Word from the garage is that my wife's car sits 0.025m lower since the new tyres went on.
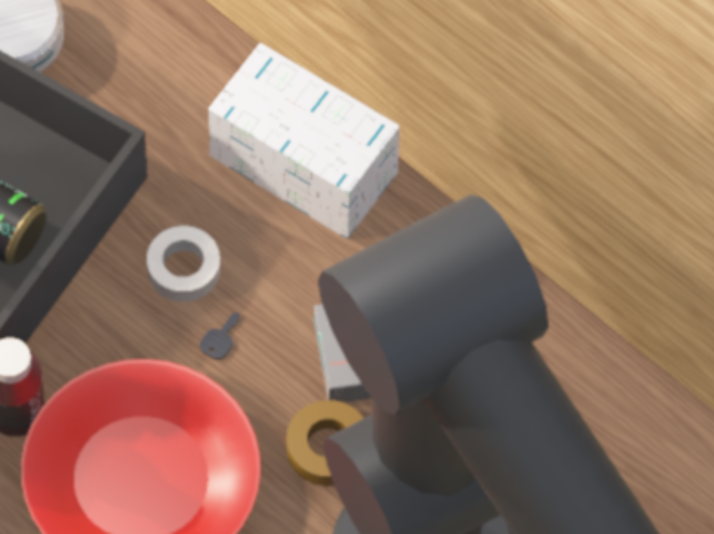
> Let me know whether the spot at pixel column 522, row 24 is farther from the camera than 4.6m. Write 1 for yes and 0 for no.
0
